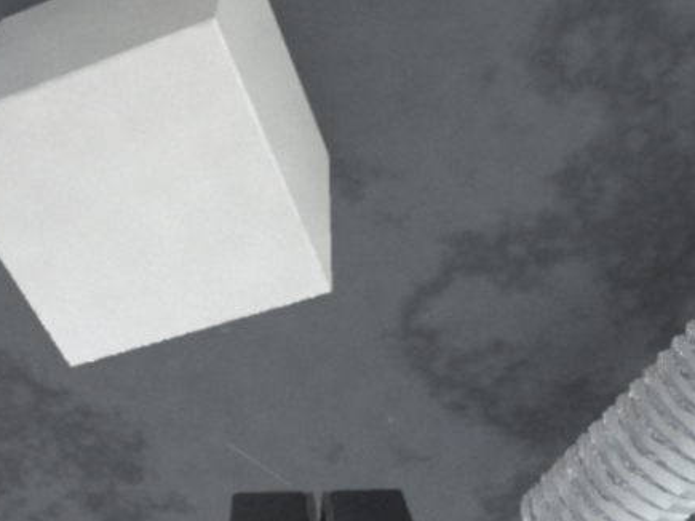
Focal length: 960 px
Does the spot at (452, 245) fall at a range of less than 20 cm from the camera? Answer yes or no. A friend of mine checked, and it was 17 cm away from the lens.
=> yes
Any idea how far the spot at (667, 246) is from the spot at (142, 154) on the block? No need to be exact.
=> 10 cm
